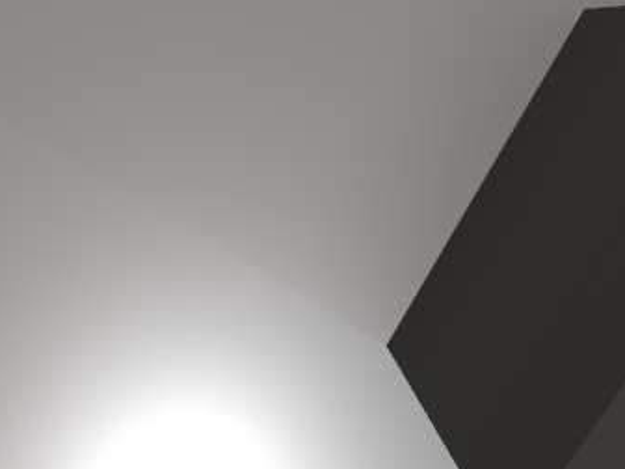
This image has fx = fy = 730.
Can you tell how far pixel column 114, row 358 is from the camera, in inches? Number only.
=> 7.4
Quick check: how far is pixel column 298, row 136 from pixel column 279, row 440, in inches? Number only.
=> 3.3
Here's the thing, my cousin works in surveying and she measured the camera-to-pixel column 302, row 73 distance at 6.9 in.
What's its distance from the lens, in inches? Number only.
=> 6.9
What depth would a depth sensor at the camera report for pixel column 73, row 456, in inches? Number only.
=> 7.6
